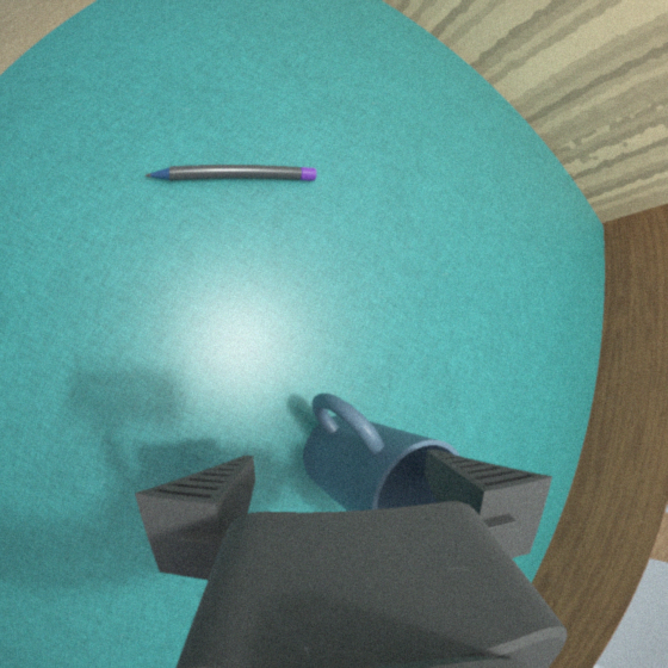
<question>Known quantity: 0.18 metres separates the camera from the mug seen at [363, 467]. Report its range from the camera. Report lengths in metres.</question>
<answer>0.18</answer>
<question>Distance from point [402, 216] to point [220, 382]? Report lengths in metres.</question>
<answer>0.24</answer>
